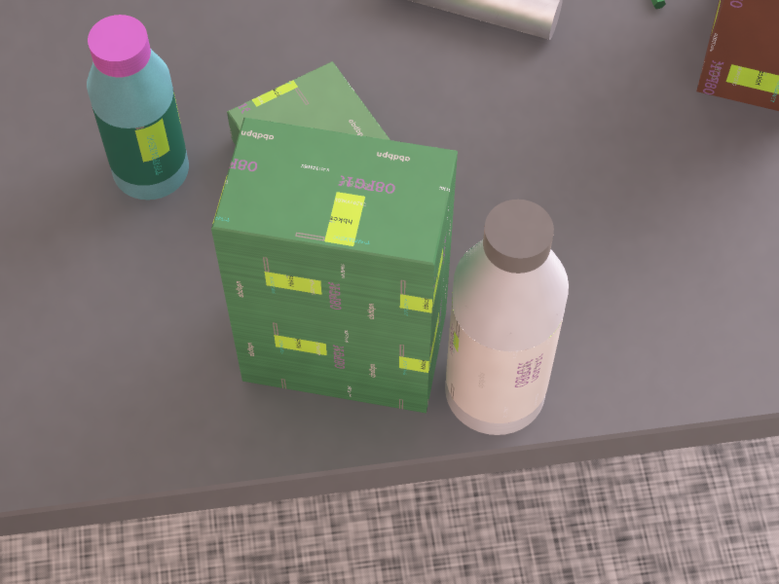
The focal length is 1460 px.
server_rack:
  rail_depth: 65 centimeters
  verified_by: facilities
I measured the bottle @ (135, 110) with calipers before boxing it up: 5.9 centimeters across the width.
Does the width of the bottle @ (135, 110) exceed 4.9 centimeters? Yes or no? Yes.
